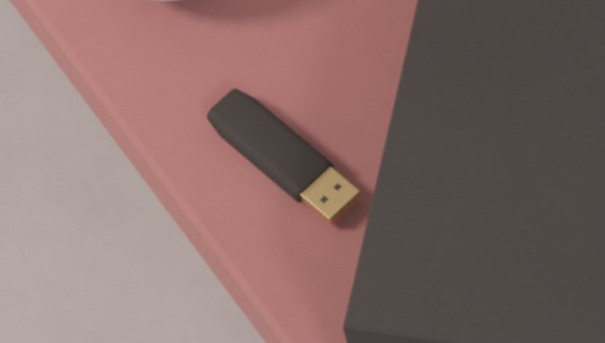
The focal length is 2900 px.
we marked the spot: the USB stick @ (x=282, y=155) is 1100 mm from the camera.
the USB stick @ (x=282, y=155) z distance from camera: 1100 mm
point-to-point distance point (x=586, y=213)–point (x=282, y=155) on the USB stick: 152 mm
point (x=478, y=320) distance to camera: 978 mm
